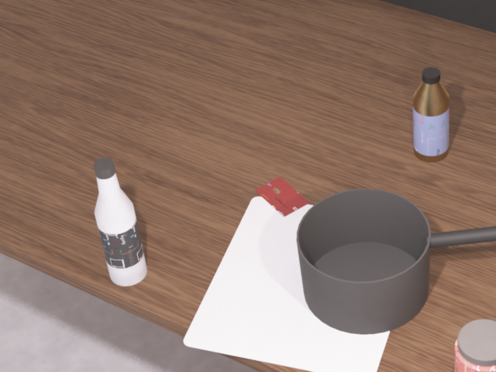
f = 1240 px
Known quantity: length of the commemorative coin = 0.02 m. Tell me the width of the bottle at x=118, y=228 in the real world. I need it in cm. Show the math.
Distance from the camera: about 188.2 cm
Edges: (98, 226), (135, 217)
Apparent size = sqrt((135 - 98)^2 + (226 - 217)^2) = 38 px
True size = distance from the camera * apparent size / focal length = 188.2 * 38 / 1240 = 5.8 cm
